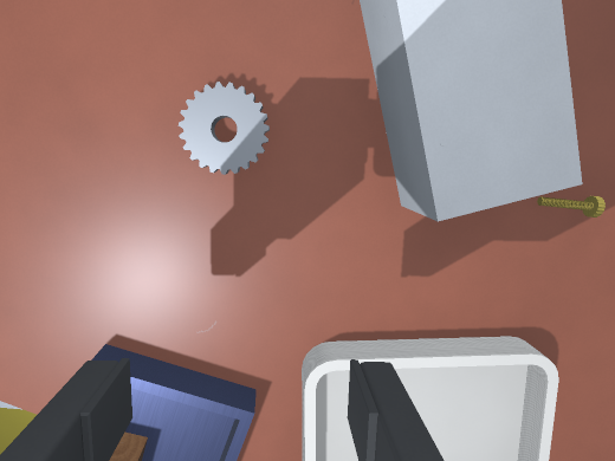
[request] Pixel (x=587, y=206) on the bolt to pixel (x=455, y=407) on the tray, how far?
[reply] 113mm
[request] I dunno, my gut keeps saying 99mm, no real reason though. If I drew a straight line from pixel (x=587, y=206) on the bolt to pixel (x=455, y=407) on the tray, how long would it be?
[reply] 113mm
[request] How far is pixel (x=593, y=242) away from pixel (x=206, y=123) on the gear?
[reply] 186mm
